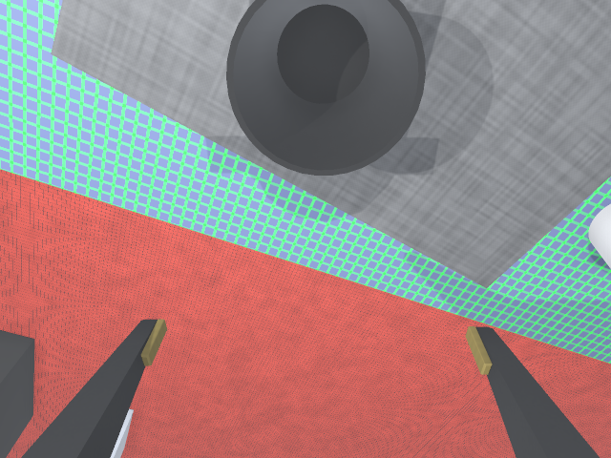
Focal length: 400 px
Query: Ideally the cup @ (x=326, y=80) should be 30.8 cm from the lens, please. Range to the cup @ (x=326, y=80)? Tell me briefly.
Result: 24.2 cm, roughly.
